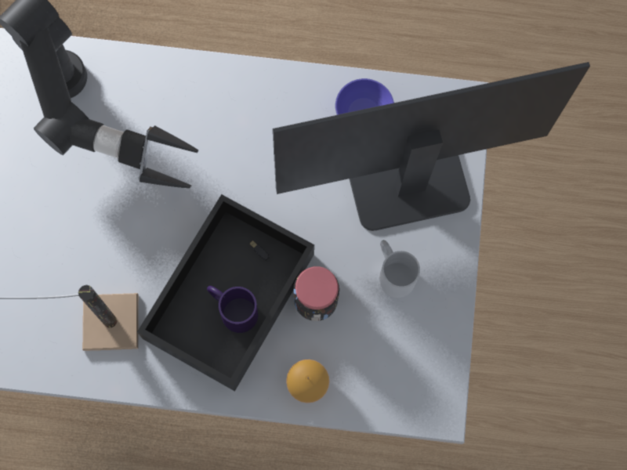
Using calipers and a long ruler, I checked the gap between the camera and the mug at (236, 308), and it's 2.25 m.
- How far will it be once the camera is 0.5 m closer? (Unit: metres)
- 1.75 m
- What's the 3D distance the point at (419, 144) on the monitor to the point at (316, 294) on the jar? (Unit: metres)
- around 0.35 m
